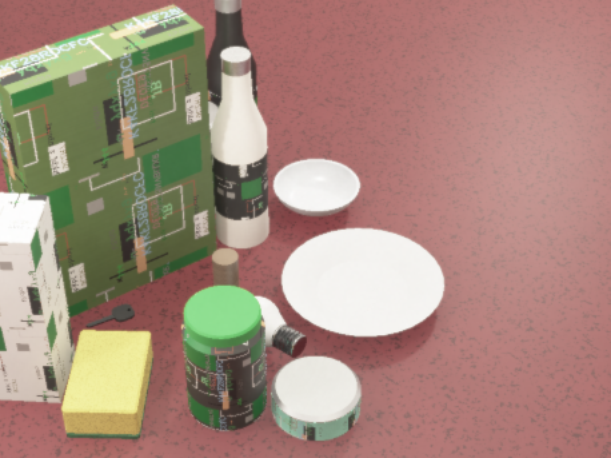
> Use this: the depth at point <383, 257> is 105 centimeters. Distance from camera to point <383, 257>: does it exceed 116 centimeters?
No.
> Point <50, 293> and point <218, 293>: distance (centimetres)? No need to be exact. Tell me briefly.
It comes to 13 centimeters.
